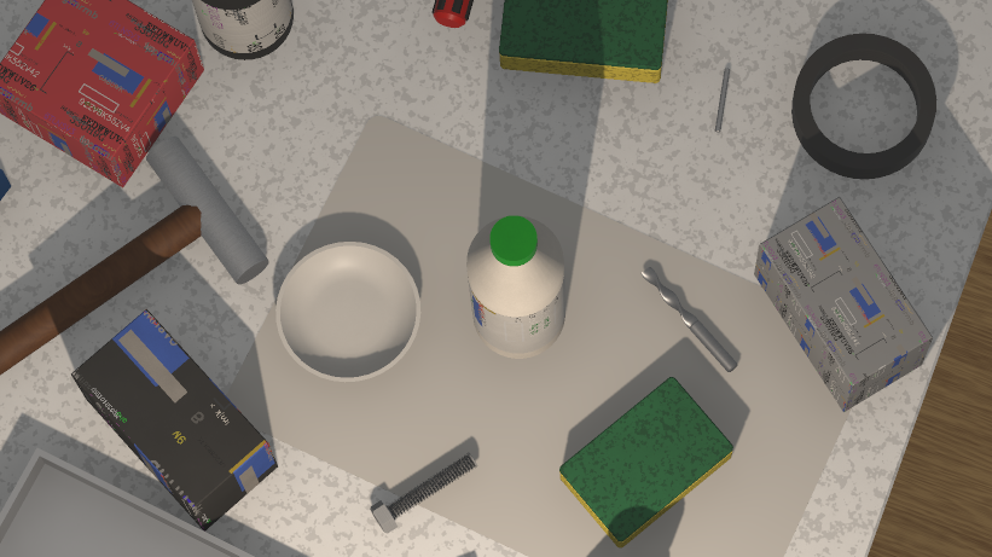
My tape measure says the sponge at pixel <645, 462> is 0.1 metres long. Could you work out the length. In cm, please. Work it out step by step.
Physical size ~ 10.0 cm (as stated)
There's nothing to calculate: the length is 10.0 cm.
